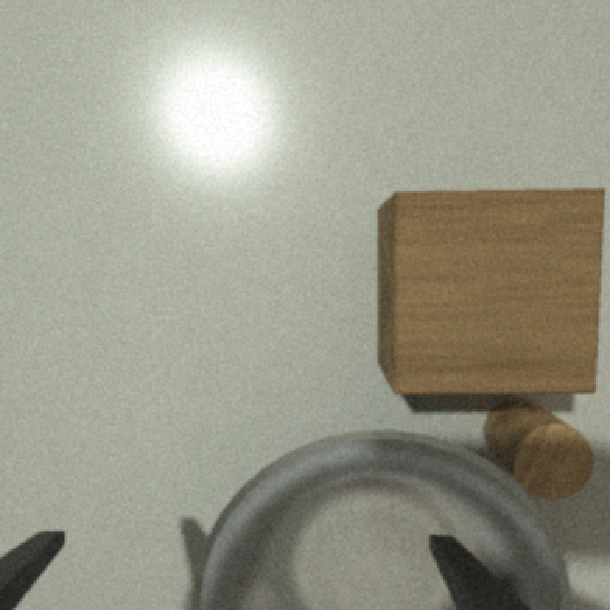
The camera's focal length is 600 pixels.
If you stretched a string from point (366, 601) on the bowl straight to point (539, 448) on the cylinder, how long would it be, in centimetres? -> 9.5 cm
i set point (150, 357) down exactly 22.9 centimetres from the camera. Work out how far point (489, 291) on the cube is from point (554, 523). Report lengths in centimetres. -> 11.7 cm
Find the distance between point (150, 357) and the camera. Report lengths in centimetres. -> 22.9 cm
